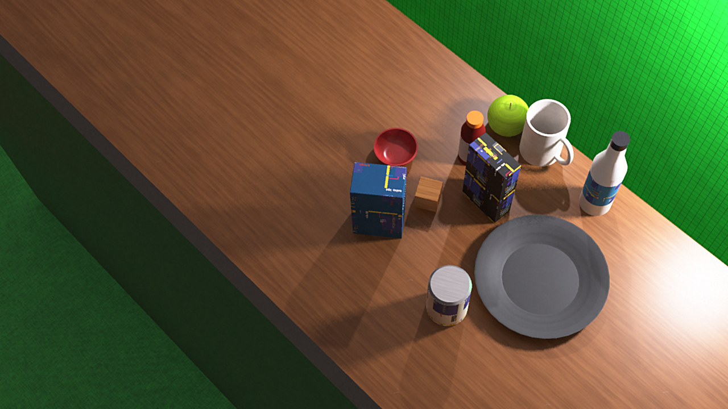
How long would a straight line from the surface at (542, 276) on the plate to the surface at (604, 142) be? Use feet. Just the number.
2.4

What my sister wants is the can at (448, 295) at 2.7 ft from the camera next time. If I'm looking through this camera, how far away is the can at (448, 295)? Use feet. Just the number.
5.4

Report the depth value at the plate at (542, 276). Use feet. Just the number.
5.8

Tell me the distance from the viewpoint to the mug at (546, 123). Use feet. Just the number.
6.1

